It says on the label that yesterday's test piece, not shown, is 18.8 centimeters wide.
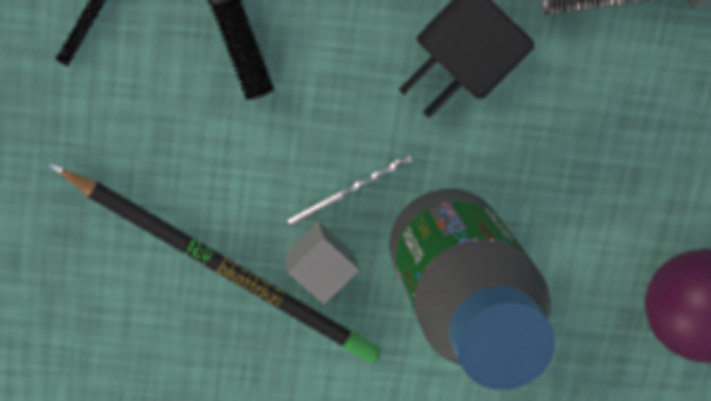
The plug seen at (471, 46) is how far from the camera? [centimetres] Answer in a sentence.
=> In camera coordinates, the plug seen at (471, 46) has a depth of 39.1 centimeters.
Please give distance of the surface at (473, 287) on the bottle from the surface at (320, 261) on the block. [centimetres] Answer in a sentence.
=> The direct distance between the surface at (473, 287) on the bottle and the surface at (320, 261) on the block works out to 7.2 centimeters.
